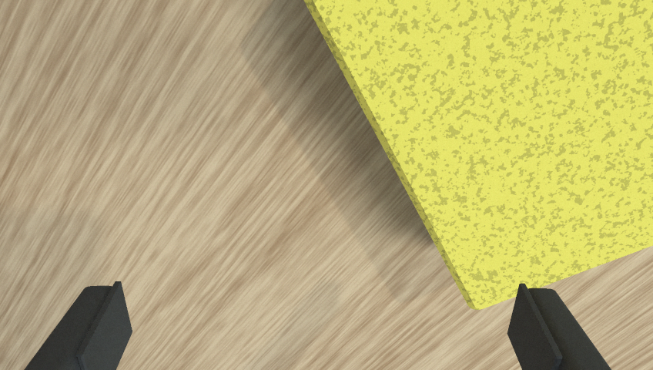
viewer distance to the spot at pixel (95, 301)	0.1 m
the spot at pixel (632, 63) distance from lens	0.12 m
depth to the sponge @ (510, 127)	0.13 m
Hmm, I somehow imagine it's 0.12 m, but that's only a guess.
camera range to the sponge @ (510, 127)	0.13 m
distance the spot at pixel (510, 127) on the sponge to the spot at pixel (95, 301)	0.1 m
